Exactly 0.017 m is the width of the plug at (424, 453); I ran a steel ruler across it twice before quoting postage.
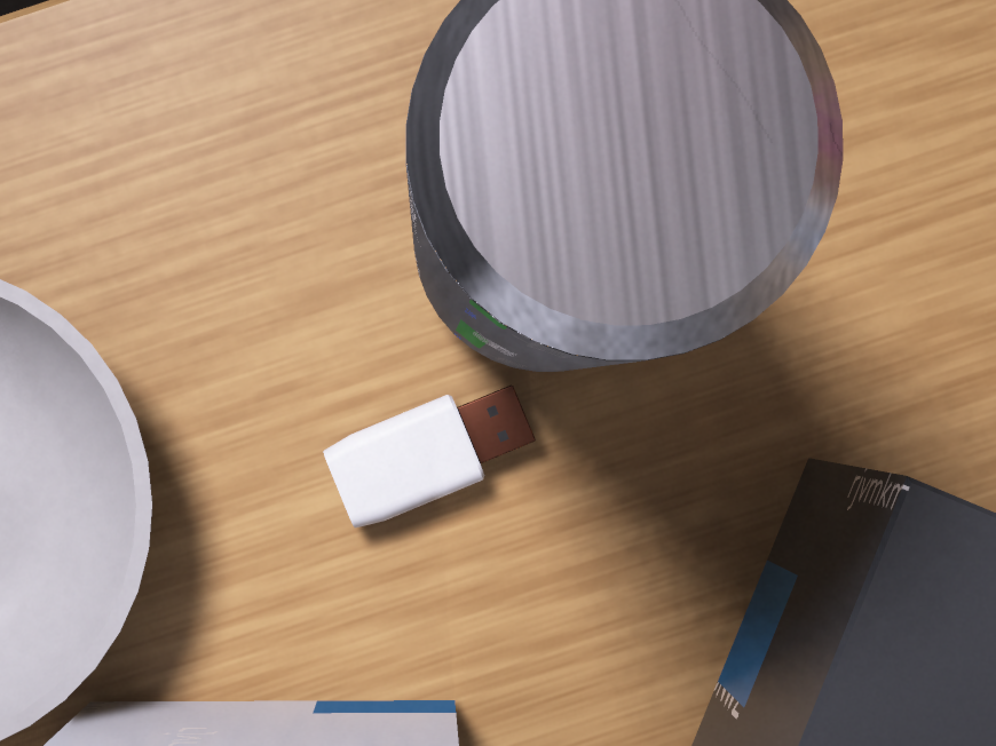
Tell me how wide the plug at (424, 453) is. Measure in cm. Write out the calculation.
True span = 1.7 cm (as stated)
No estimate is needed, so the answer is 1.7 cm.
